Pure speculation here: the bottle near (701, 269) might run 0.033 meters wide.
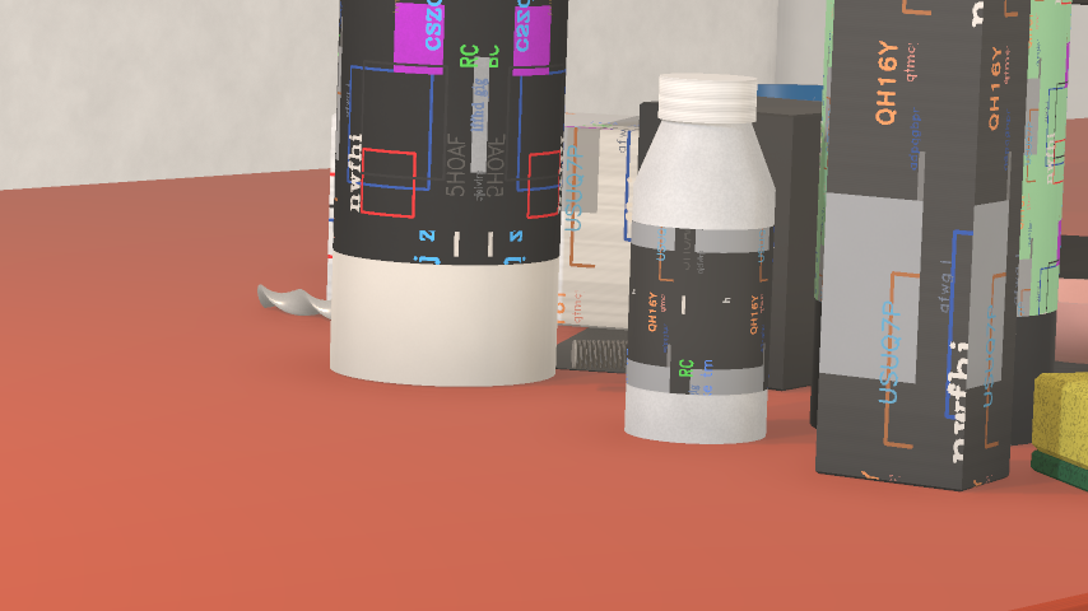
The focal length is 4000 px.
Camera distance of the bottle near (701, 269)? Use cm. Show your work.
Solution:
Physical size ≈ 4.3 cm
Opposite edges: (631, 256), (773, 261)
Size in the image = sqrt((773 - 631)^2 + (261 - 256)^2) = 142 px
Depth = focal length * physical size / size in the image = 4000 * 4.3 / 142 = 121.1 cm
